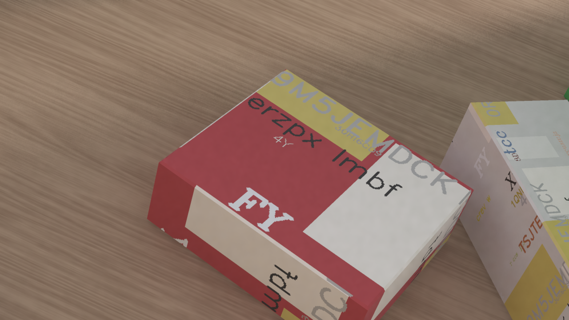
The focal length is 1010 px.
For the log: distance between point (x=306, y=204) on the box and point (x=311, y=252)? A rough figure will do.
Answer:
2 cm
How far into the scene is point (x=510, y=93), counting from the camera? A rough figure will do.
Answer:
45 cm
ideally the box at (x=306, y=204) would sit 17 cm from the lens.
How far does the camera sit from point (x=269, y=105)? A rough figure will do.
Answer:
36 cm
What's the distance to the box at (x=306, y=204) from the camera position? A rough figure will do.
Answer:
33 cm
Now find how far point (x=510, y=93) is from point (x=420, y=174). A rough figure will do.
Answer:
12 cm
